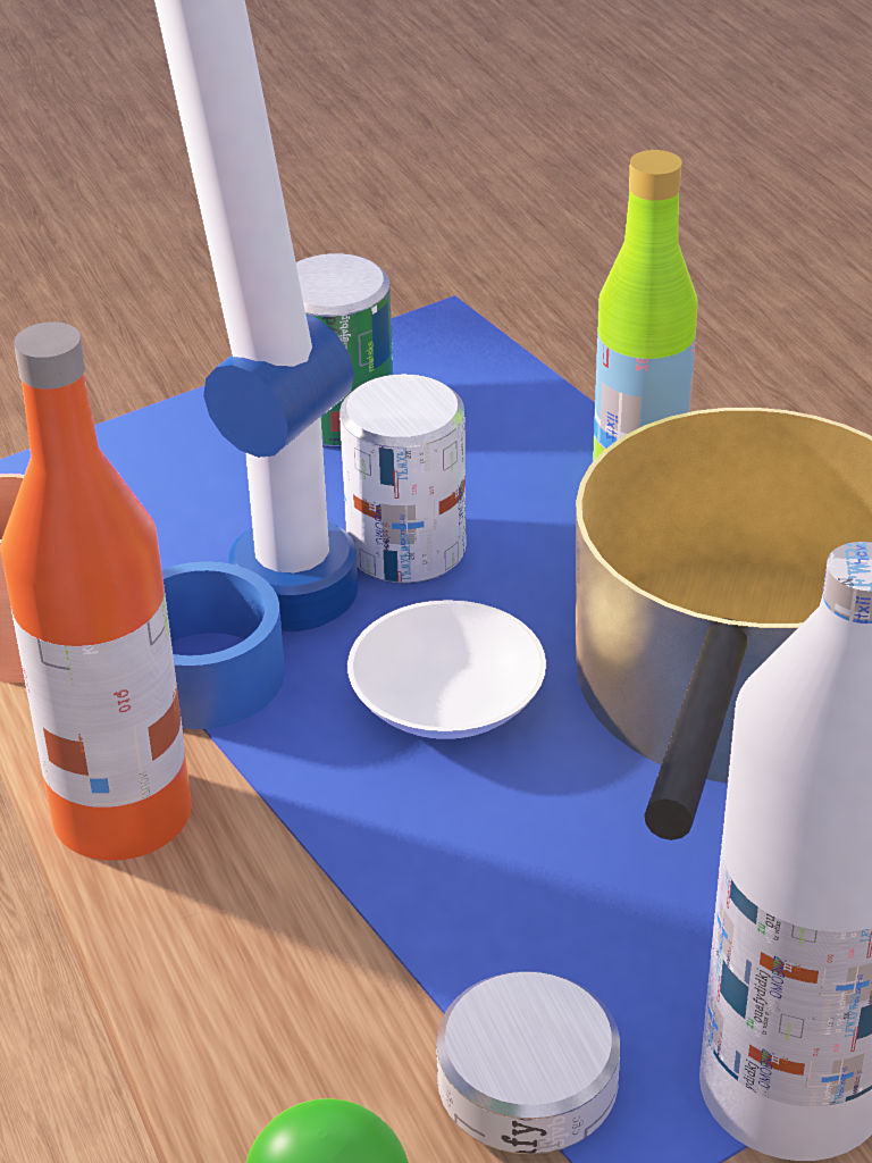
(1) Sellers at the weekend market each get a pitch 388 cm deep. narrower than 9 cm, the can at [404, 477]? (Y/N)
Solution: Y
